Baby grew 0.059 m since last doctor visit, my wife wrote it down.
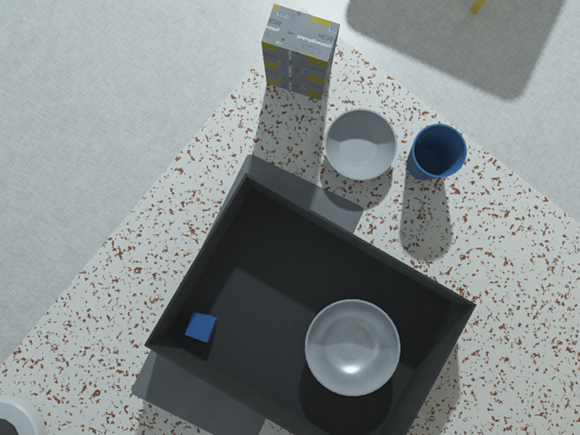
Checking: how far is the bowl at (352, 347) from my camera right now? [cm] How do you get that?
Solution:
True size ≈ 15.0 cm
Edge pixels: (305, 347), (399, 347)
Apparent size = 399 - 305 = 94 px
Focal length ≈ 590 px
Depth = focal length × true size / apparent size = 590 × 15.0 / 94 = 94.1 cm
